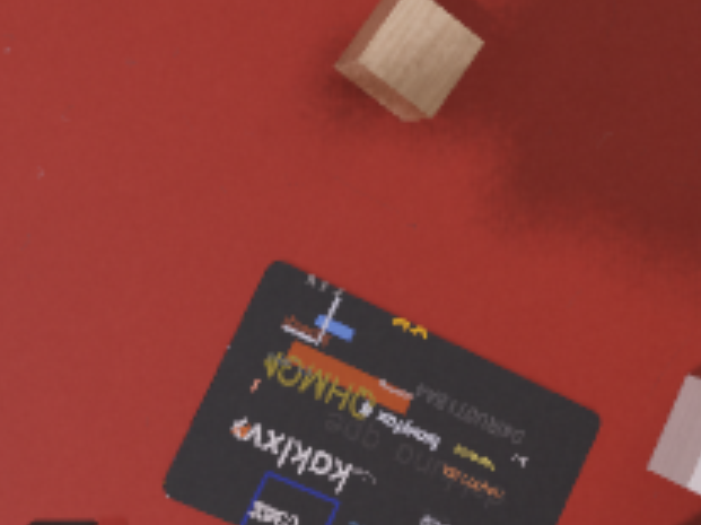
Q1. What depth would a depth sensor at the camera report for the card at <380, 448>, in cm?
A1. 28.4 cm

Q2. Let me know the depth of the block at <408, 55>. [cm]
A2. 25.9 cm

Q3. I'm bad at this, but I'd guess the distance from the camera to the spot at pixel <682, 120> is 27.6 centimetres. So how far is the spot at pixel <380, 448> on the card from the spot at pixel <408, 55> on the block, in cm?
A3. 8.5 cm

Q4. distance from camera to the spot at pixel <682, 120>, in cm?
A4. 29.7 cm

